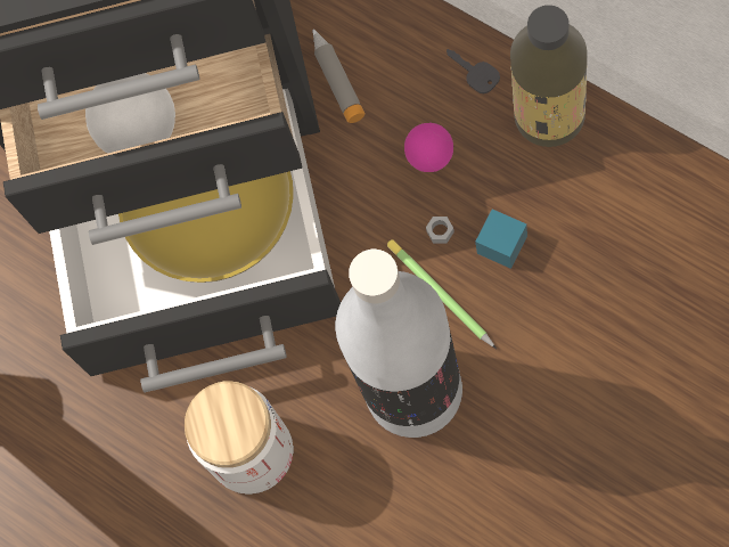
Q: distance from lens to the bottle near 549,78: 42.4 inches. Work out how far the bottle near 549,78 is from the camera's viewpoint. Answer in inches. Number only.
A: 42.4
